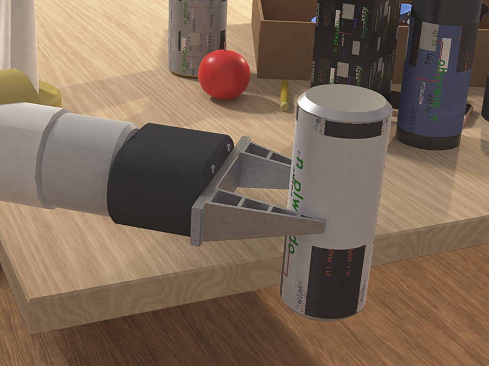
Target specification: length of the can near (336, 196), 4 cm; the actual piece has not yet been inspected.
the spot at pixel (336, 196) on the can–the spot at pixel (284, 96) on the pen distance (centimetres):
56
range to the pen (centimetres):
104
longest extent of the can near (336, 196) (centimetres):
14
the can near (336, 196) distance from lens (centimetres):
49
